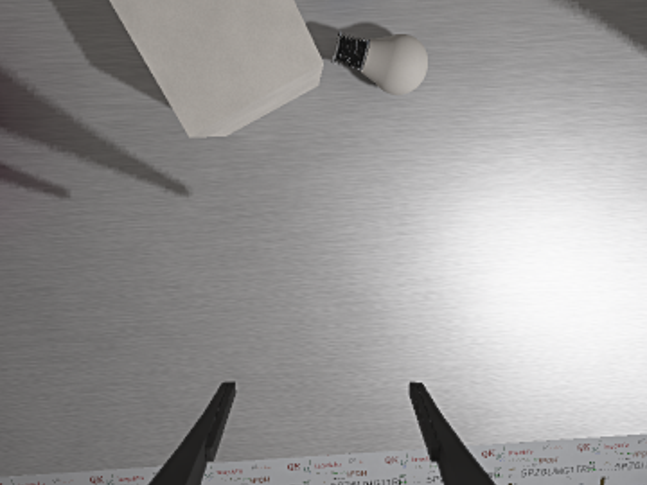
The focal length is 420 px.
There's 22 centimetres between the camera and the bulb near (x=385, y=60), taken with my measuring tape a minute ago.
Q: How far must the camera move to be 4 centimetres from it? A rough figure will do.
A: It works out to 18 centimetres.
